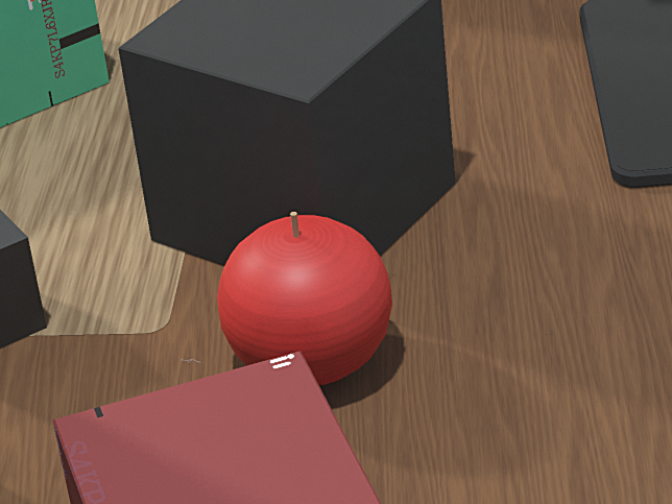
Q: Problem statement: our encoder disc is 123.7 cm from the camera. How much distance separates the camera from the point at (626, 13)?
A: 110.6 cm
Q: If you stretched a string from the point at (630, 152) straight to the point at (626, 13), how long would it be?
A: 11.6 cm
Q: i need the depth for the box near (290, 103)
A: 91 cm
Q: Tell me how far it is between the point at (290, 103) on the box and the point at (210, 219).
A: 8.6 cm
